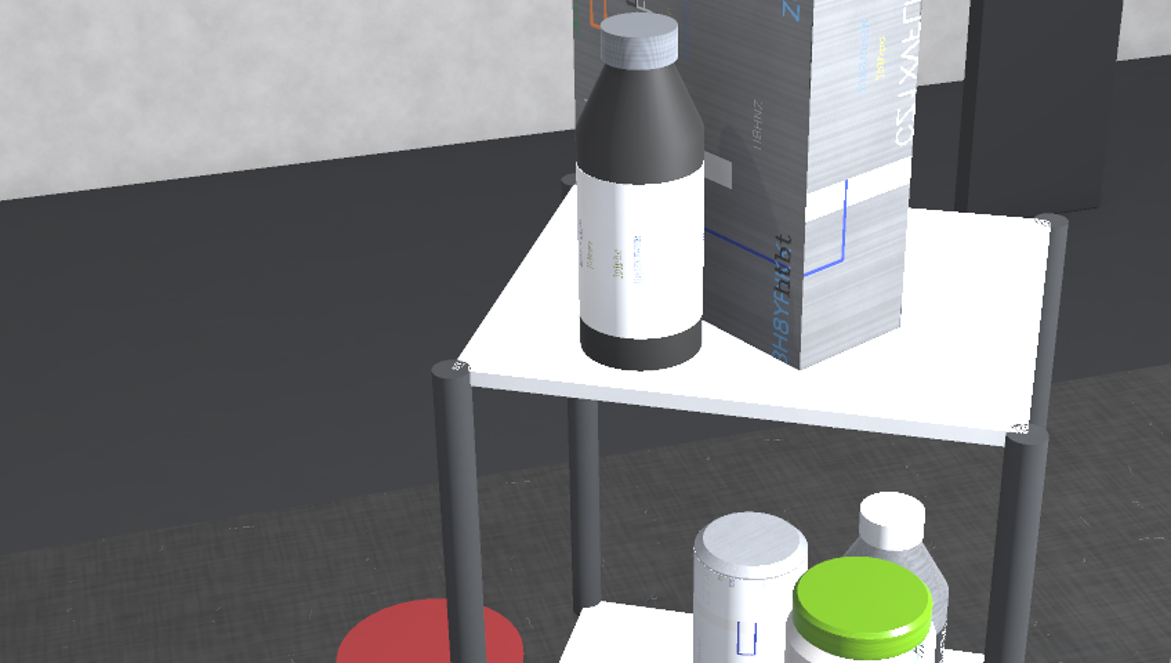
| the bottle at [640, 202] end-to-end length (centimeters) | 14.4 |
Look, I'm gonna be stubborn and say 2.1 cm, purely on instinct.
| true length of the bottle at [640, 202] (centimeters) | 14.4 |
